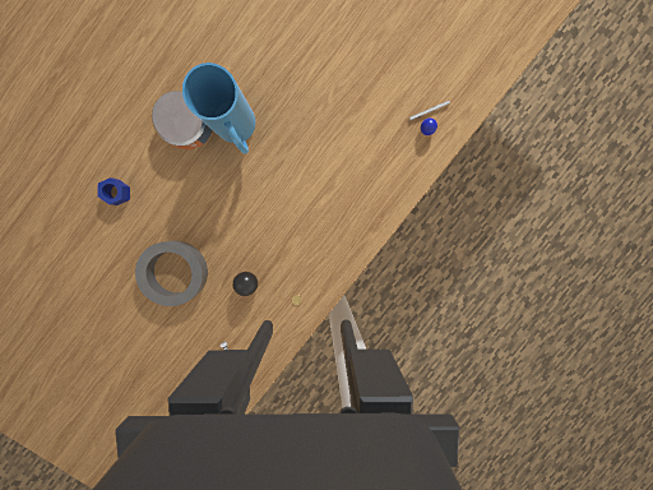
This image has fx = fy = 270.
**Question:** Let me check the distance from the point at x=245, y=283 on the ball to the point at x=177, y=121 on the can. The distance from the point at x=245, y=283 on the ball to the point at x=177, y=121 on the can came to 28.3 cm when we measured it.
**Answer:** Based on your figure, 28.3 cm.

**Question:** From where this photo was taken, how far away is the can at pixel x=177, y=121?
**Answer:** The camera is 43.7 cm from the can at pixel x=177, y=121.

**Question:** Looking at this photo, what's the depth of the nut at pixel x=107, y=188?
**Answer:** It's 46.6 cm away.

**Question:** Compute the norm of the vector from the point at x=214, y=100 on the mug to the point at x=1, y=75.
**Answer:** I get 35.9 cm.

